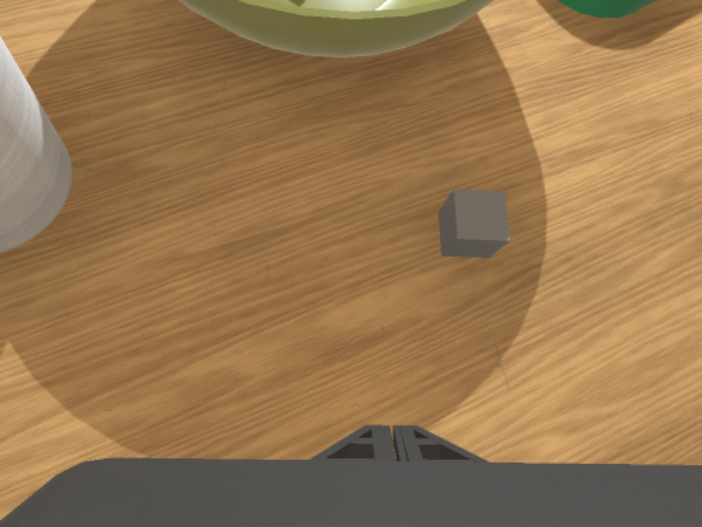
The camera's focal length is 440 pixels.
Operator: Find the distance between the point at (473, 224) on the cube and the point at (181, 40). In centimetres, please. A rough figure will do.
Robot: ~15 cm
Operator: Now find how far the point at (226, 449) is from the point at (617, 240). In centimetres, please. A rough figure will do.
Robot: ~18 cm
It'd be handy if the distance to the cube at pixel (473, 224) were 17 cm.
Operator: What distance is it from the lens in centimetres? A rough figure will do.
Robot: ~16 cm
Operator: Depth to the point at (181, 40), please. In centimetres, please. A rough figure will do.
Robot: ~20 cm
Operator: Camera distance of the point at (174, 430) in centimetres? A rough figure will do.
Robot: ~15 cm
